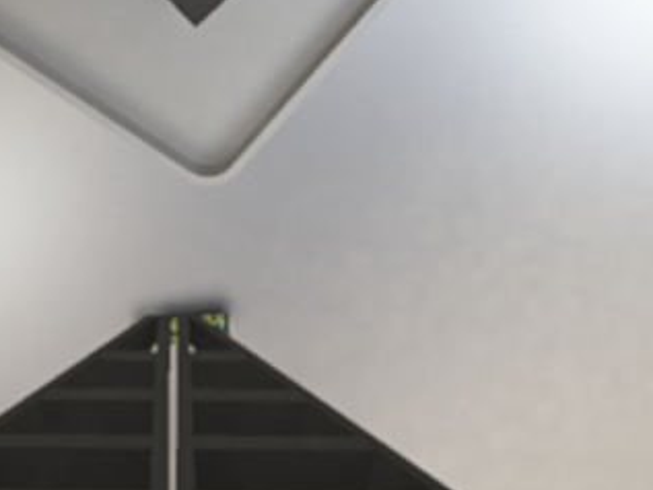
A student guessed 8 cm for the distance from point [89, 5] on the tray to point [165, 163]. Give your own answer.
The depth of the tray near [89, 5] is 40 cm.
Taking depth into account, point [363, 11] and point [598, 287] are 24 cm apart.
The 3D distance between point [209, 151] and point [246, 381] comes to 36 cm.
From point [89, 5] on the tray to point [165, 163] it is 9 cm.
